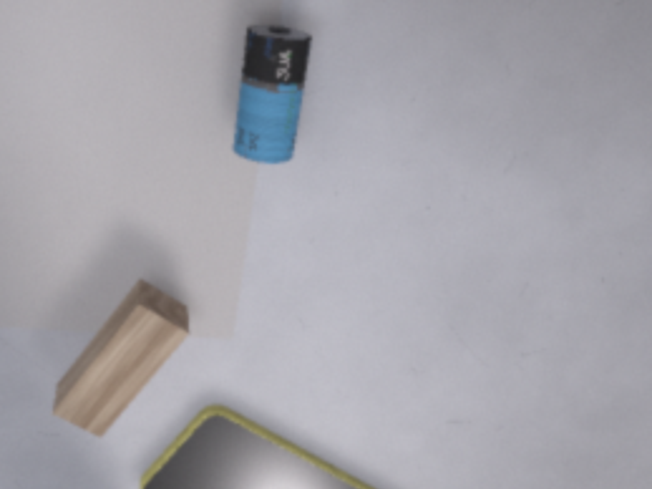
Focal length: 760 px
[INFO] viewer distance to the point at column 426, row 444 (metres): 0.44
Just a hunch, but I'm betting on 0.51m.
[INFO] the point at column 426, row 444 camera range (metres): 0.44
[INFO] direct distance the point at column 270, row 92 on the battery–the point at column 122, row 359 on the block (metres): 0.14
